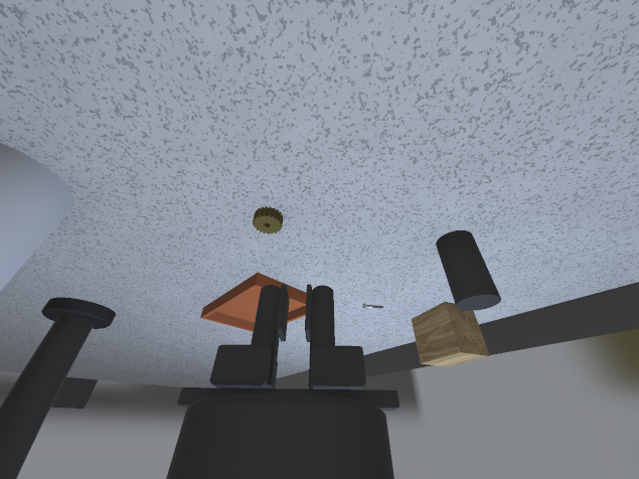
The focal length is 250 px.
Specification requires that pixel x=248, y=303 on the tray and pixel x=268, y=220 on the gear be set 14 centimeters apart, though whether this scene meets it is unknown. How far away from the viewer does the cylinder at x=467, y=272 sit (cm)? roughly 21.3 cm
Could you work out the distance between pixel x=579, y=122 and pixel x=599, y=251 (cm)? roughly 19 cm
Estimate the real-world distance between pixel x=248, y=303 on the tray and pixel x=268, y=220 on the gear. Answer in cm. roughly 20.9 cm
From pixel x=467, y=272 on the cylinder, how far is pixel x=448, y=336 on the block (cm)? roughly 18.1 cm
